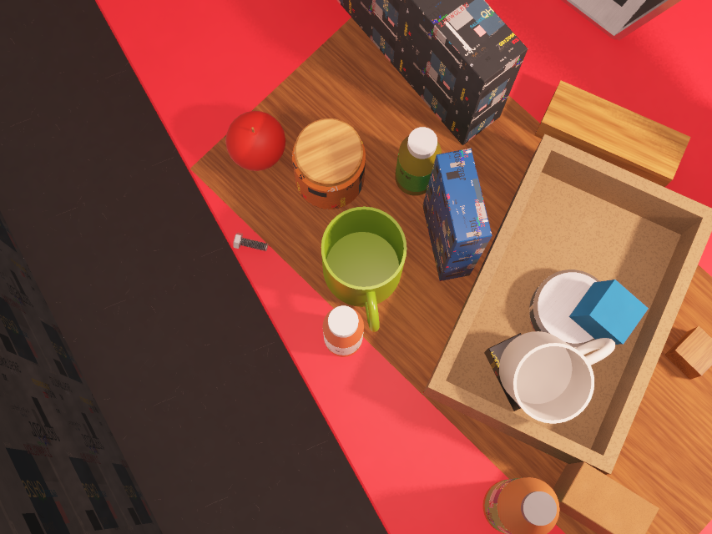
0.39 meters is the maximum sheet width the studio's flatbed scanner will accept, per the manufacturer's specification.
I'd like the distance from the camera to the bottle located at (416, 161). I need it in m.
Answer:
1.068 meters
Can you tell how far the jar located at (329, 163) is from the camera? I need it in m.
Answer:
1.071 meters
